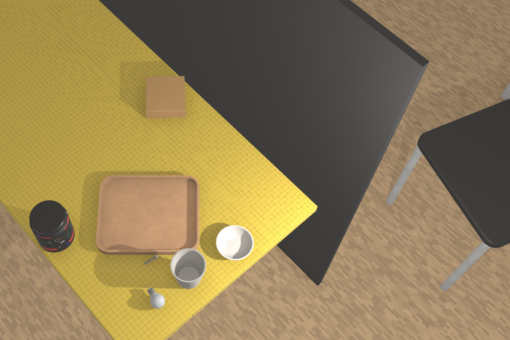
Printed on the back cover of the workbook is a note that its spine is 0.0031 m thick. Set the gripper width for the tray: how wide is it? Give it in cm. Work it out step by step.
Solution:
Distance ≈ 155.1 cm
Edges: (98, 214), (199, 214)
Apparent size = 199 - 98 = 101 px
Focal length ≈ 670 px
Real size = distance * apparent size / focal length = 155.1 * 101 / 670 = 23.4 cm
